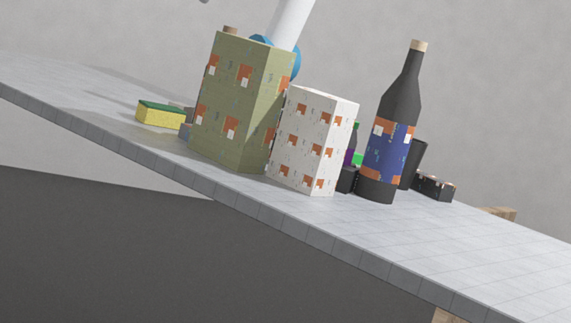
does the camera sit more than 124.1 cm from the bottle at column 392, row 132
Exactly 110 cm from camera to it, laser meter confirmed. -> No
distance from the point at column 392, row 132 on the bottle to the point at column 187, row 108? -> 38.7 cm
